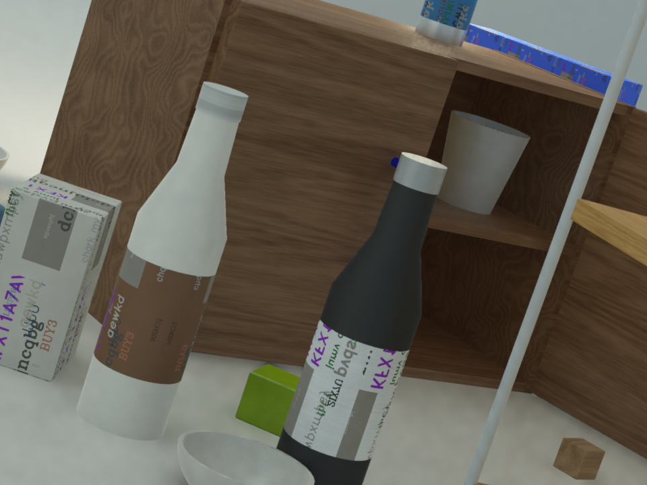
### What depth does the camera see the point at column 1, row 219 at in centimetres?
145.3

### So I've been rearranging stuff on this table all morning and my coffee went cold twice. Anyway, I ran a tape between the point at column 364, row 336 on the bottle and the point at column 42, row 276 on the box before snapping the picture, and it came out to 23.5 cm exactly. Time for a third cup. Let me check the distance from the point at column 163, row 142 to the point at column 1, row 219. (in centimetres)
20.1

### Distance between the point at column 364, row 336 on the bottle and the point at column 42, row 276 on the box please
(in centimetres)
23.5

